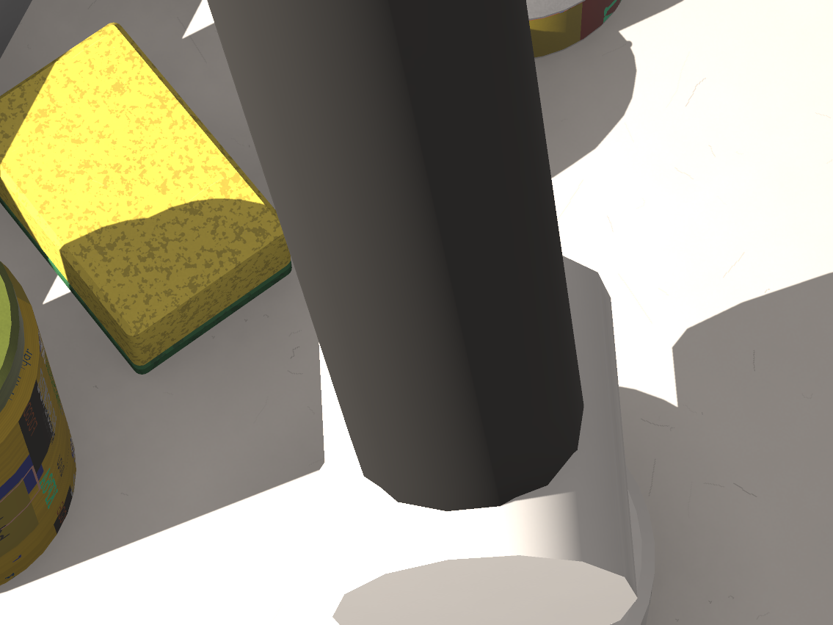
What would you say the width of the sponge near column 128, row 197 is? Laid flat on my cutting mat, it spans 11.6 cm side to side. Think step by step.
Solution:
True span ≈ 11.6 cm (given)
There's nothing to calculate: the width is 11.6 cm.
